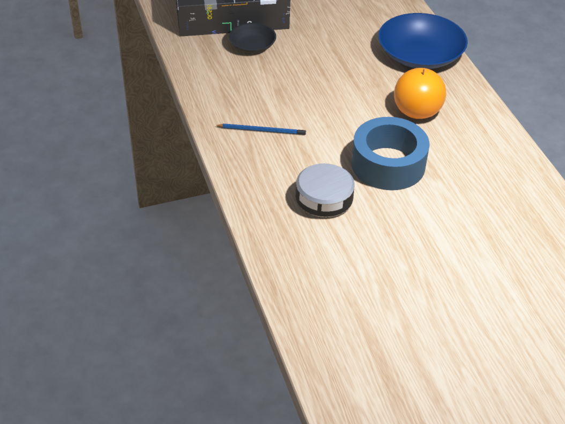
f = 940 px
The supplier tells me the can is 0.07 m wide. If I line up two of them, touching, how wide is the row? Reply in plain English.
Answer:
That would be 0.14 m.
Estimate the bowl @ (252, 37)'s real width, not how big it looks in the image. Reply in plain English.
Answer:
For the bowl @ (252, 37), the width is 0.07 m.
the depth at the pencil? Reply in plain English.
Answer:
The camera is separated from the pencil by 1.26 m.
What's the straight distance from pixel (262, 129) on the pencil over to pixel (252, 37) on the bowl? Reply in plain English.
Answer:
The vector from pixel (262, 129) on the pencil to pixel (252, 37) on the bowl has a length of 0.21 m.
